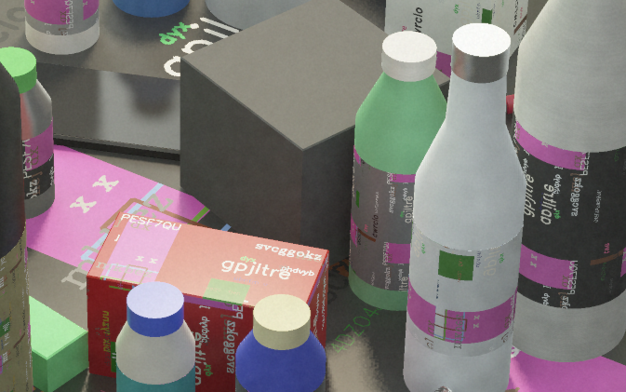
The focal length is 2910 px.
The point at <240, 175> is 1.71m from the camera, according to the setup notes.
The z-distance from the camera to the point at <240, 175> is 1.71m.
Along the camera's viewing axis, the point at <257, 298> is 1.58m out.
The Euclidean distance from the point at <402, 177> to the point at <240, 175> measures 0.12m.
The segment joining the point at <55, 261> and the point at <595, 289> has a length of 0.32m.
